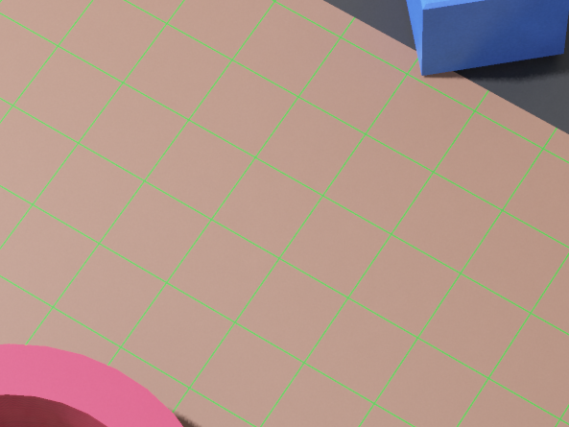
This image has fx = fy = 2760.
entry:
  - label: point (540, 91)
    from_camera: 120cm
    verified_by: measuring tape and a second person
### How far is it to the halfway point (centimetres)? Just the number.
60

